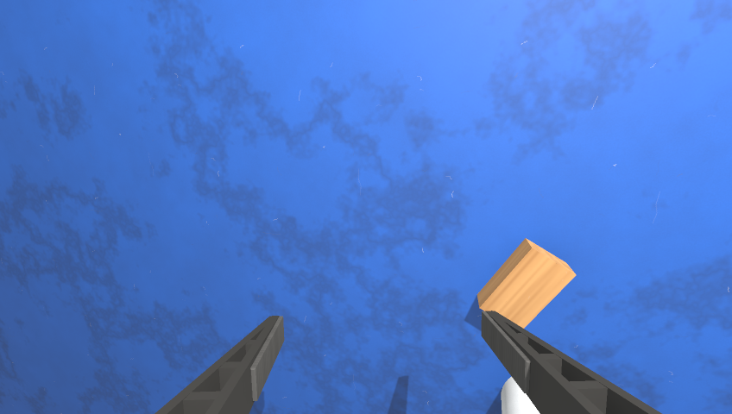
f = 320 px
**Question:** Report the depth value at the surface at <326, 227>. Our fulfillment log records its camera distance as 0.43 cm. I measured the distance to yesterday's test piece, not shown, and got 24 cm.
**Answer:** Roughly 25 cm. The 0.43 cm figure must have the wrong number or unit.

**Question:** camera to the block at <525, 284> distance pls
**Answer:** Approx. 21 cm.

